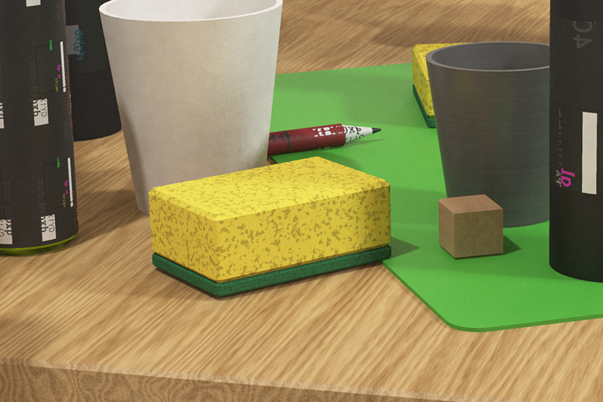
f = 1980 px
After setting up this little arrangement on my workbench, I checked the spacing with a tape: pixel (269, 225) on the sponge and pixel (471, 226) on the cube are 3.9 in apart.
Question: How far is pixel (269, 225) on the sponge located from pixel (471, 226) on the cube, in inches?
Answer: 3.9

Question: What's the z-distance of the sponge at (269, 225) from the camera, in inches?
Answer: 34.9

